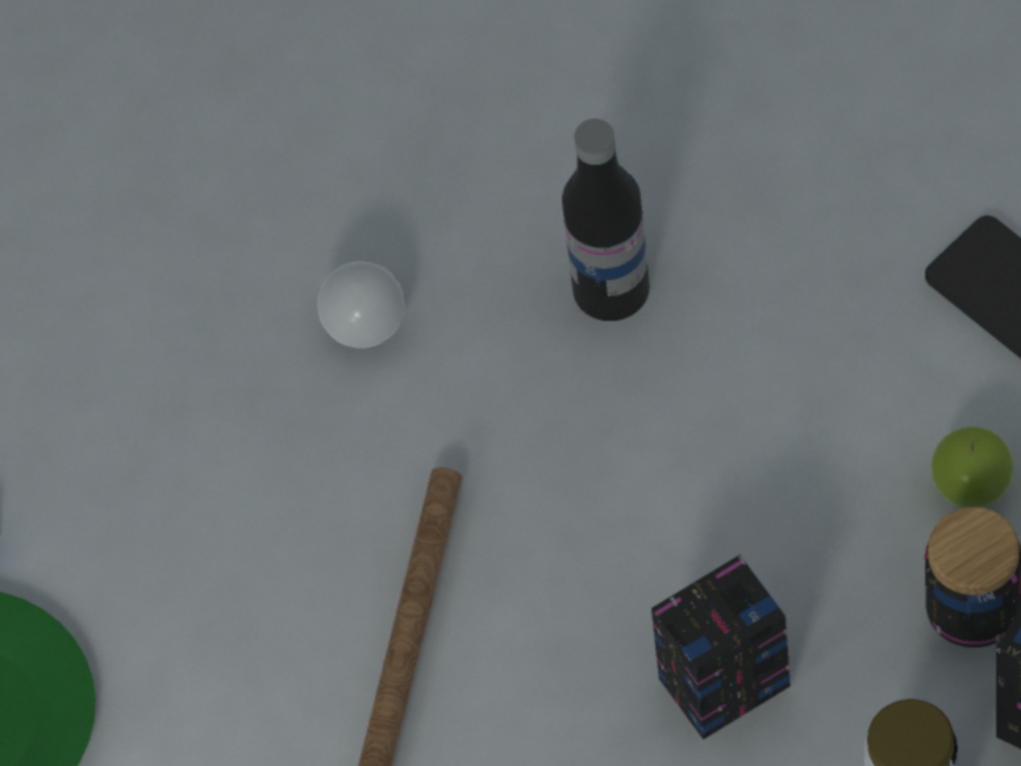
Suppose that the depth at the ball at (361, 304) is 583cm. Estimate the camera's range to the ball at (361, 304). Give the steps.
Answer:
Depth ≈ 583.0 cm (from the question)
There's nothing to calculate: the depth is 583.0 cm.
